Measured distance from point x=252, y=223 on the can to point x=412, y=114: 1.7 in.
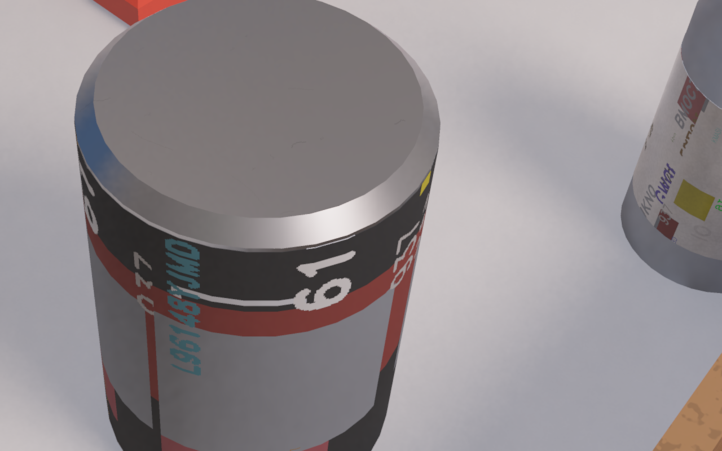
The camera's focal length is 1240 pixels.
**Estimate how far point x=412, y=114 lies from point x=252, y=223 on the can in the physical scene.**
1.7 in

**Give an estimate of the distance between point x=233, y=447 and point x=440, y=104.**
6.7 in

